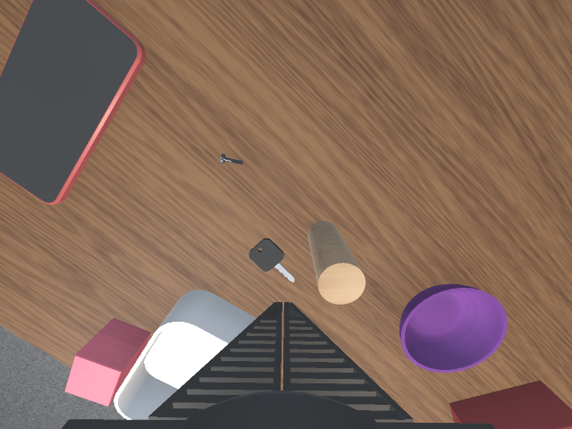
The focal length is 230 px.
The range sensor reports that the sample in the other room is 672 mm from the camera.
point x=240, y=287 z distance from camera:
216 mm.
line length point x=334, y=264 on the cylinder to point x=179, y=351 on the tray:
207 mm.
